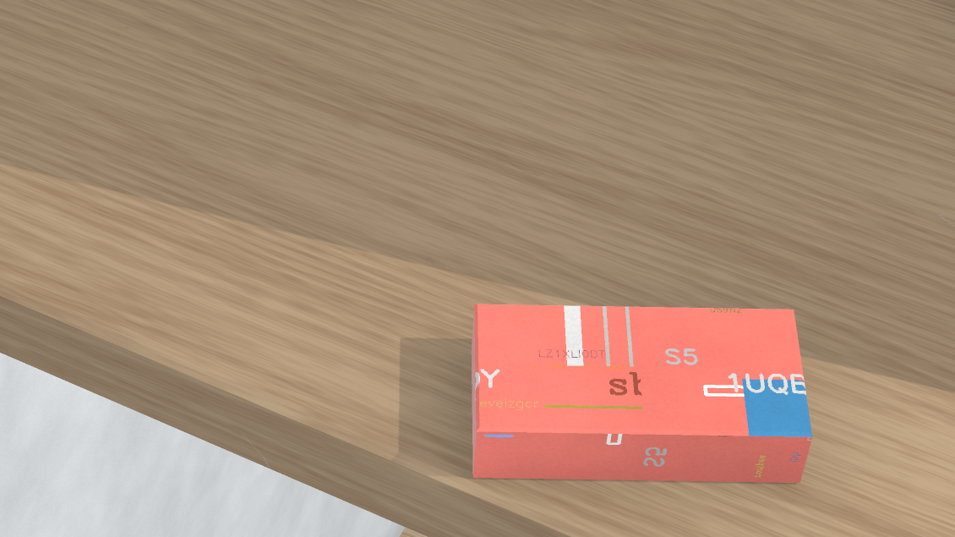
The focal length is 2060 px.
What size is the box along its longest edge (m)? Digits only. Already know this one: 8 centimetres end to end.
0.08
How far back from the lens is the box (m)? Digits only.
0.494
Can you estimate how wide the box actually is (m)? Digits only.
0.043
